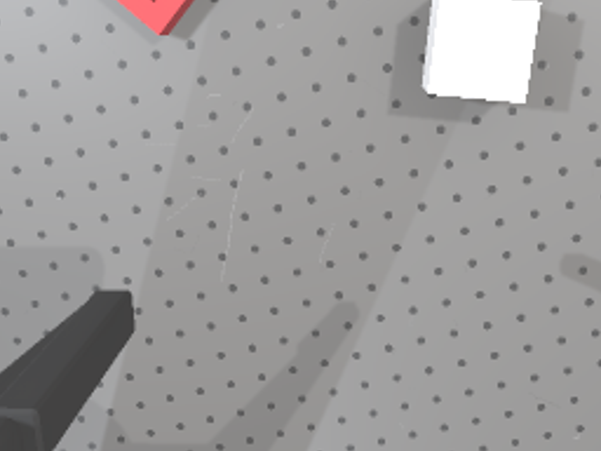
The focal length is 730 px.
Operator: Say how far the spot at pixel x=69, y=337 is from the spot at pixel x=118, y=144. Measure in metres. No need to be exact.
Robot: 0.19 meters
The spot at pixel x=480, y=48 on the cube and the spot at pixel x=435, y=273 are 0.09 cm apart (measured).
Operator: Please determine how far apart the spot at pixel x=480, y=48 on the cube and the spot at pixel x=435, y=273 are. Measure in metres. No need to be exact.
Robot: Roughly 0.09 meters. The 0.09 cm figure must have the wrong number or unit.
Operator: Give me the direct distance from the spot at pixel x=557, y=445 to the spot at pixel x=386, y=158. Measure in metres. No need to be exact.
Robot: 0.14 meters
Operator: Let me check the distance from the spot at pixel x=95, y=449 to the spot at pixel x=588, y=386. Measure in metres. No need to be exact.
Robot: 0.21 meters
